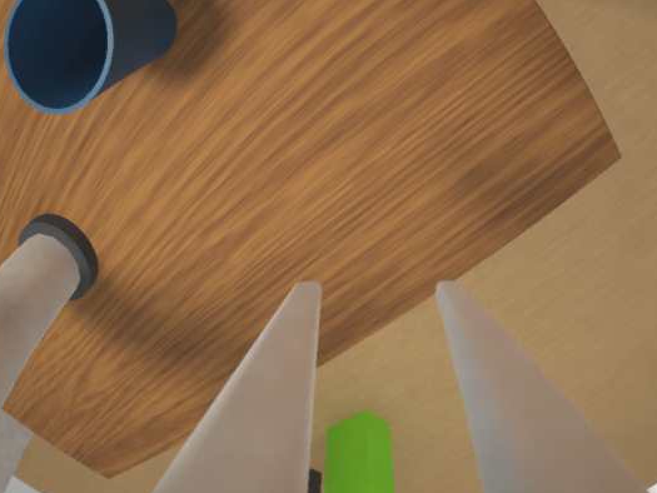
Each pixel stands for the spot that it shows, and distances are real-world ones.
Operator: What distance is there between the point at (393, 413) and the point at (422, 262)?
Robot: roughly 160.2 centimeters
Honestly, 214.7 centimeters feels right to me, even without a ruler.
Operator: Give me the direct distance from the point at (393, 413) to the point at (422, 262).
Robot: roughly 160.2 centimeters
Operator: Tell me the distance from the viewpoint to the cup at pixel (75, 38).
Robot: roughly 20.8 centimeters
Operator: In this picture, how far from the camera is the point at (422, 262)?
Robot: roughly 34.6 centimeters
